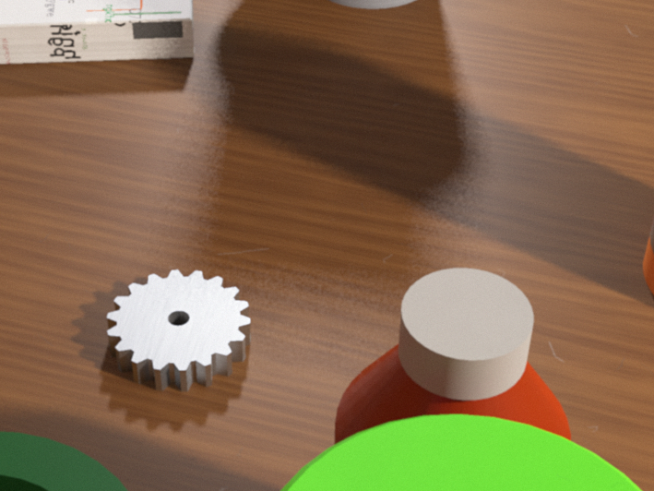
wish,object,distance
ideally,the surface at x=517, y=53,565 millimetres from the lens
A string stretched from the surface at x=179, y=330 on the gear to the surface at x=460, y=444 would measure 222 millimetres.
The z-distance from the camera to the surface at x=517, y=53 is 615 millimetres.
